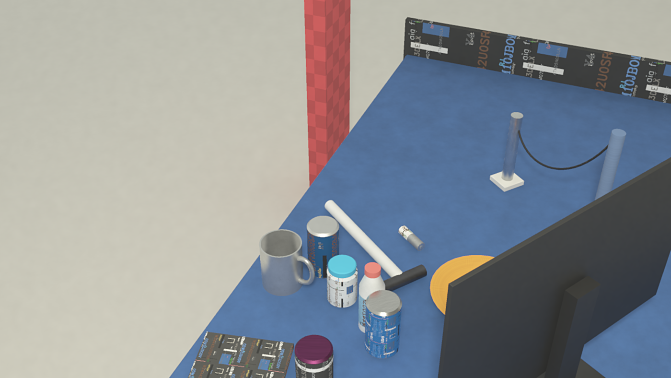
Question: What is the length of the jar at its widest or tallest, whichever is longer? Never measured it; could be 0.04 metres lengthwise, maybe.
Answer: About 0.11 metres.

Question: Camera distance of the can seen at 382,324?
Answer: About 1.42 metres.

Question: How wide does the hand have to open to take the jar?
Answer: About 0.06 metres.

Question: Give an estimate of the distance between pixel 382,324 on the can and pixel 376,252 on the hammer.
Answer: About 0.28 metres.

